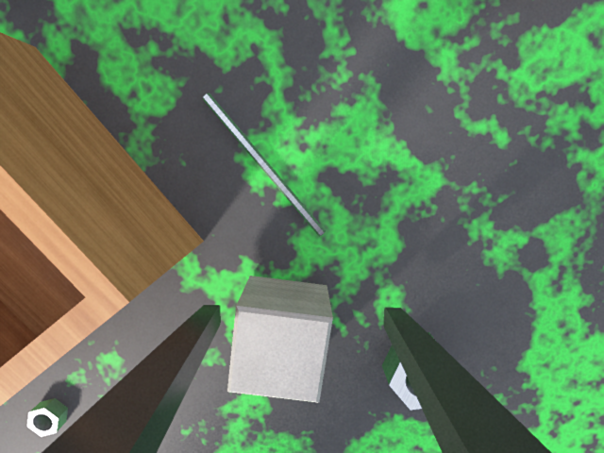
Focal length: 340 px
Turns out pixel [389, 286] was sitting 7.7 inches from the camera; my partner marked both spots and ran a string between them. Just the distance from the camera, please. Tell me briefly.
The depth of pixel [389, 286] is 7.7 inches.
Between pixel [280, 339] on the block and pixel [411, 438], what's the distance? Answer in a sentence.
A string stretched from pixel [280, 339] on the block to pixel [411, 438] would measure 5.1 inches.
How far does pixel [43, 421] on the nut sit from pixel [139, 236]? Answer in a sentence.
Going straight from pixel [43, 421] on the nut to pixel [139, 236] covers 6.5 inches.
